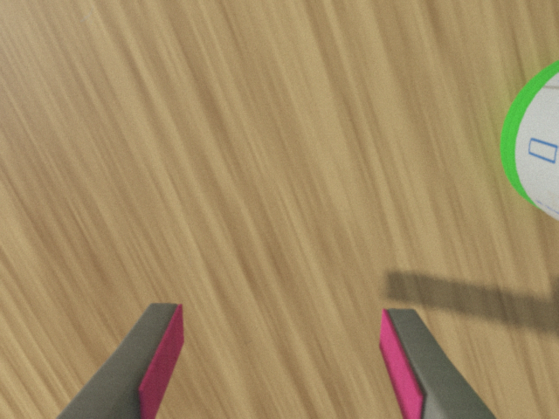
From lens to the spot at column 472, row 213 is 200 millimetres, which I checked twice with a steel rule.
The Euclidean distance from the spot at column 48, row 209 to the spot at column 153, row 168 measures 54 millimetres.
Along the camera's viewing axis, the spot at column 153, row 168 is 202 millimetres out.
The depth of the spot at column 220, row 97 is 192 millimetres.
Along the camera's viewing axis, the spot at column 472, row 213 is 200 millimetres out.
